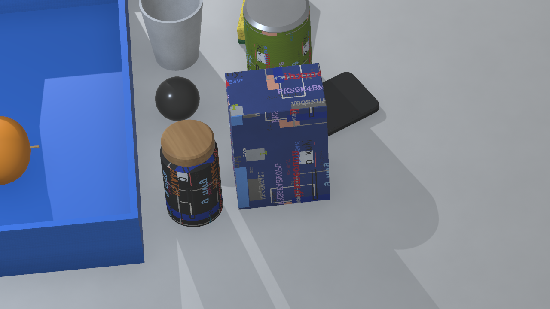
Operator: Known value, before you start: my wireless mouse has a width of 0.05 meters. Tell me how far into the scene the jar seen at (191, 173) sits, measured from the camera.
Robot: 2.22 meters
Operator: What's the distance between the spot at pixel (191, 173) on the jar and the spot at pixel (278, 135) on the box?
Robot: 0.1 meters
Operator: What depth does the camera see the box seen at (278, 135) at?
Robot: 2.22 meters
